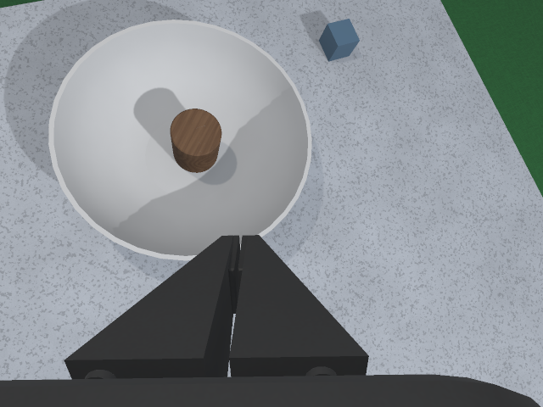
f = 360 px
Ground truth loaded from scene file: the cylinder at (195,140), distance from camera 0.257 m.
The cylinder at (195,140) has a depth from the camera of 0.257 m.
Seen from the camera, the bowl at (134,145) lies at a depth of 0.288 m.
